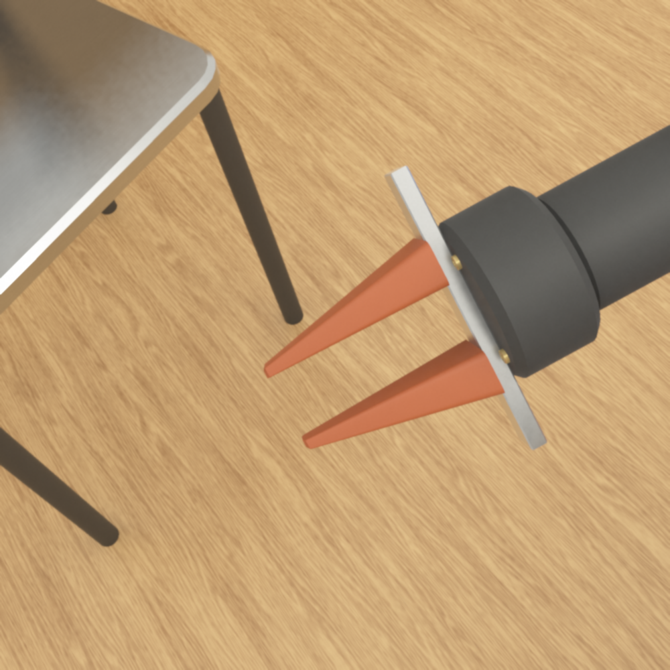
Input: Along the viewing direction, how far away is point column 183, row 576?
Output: 43.3 inches.
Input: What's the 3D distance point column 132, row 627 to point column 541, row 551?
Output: 19.3 inches.
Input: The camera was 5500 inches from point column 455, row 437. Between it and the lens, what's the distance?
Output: About 44.6 inches, going by the photo. Is 5500 inches a typo?
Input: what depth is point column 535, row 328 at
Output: 10.7 inches.
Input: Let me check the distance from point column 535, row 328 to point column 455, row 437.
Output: 34.4 inches.
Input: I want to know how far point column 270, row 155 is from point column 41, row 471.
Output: 26.2 inches.
